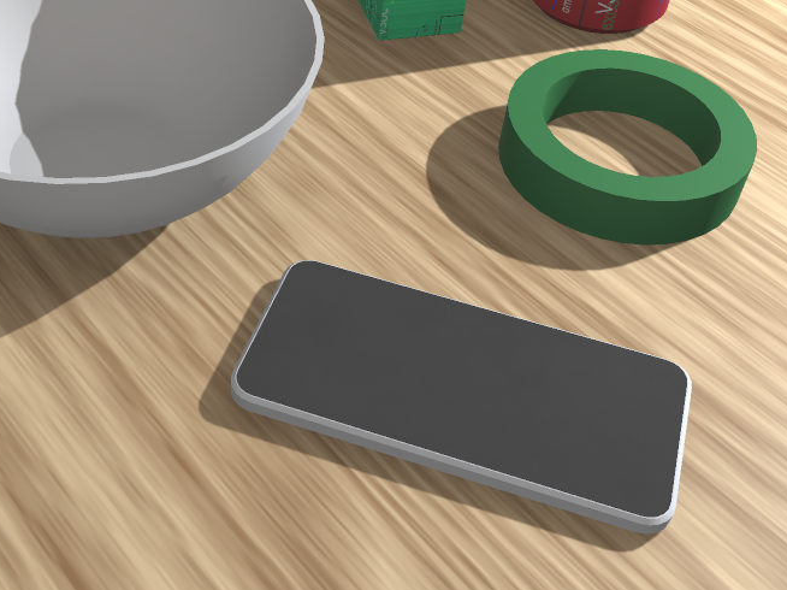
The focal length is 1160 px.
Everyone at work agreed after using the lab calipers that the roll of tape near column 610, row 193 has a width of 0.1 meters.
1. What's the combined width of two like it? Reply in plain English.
That comes to 0.2 meters.
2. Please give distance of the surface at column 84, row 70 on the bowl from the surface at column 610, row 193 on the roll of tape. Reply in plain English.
I get 0.237 meters.
